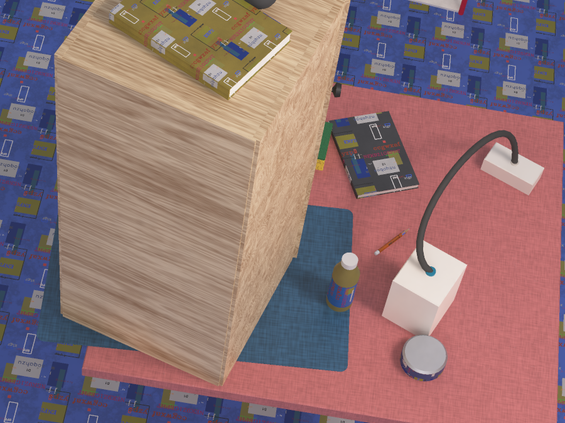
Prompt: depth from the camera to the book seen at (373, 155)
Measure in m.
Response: 3.04 metres

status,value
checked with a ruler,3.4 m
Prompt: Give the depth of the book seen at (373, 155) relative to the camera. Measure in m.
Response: 3.4 metres

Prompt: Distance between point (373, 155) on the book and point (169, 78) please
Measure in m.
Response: 1.05 metres

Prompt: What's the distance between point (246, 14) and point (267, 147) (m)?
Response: 0.23 metres

